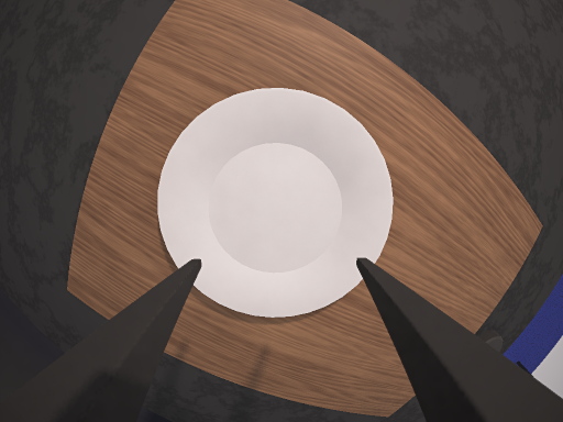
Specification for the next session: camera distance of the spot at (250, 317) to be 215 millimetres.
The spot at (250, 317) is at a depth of 259 millimetres.
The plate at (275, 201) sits 224 millimetres from the camera.
